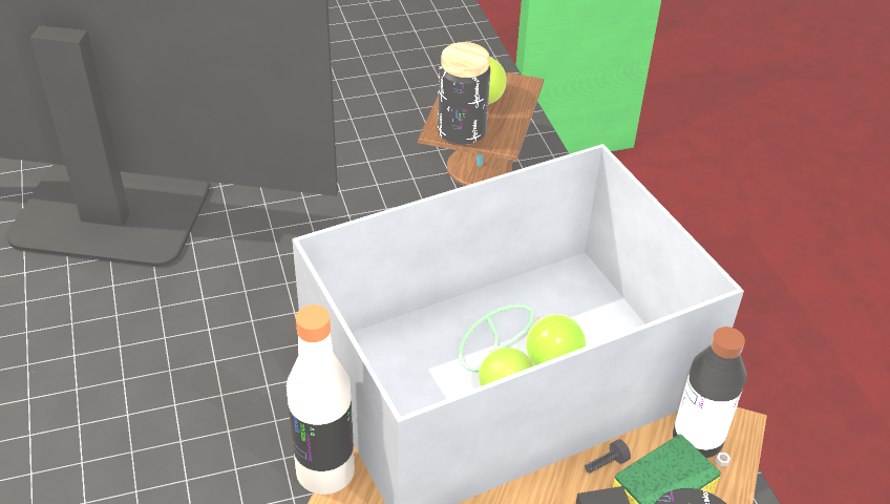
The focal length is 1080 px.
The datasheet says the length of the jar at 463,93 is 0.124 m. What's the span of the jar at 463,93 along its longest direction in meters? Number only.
0.124
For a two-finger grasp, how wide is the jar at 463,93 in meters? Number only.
0.059
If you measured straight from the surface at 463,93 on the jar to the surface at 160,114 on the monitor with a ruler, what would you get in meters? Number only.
0.355
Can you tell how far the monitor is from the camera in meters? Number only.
1.259
